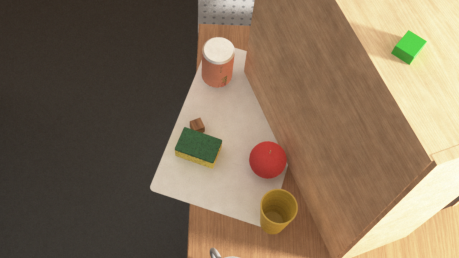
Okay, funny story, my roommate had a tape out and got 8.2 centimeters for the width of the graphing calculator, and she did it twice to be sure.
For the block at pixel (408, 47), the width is 2.9 centimeters.
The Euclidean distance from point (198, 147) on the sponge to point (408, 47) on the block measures 58 centimeters.
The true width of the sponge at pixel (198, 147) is 9.4 centimeters.
